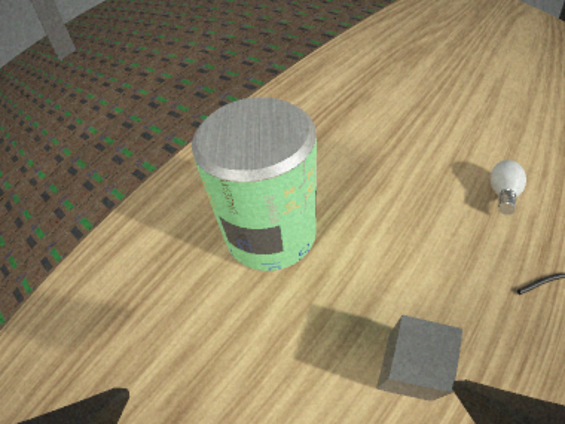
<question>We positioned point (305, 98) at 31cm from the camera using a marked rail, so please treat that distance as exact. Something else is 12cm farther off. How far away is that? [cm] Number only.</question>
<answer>43</answer>
